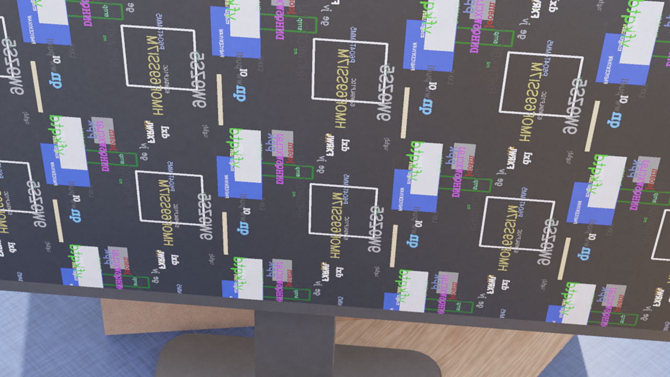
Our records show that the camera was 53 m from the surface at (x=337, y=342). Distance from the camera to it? Roughly 1.01 m. The 53 m figure must have the wrong number or unit.
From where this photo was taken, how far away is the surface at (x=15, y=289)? 0.85 m
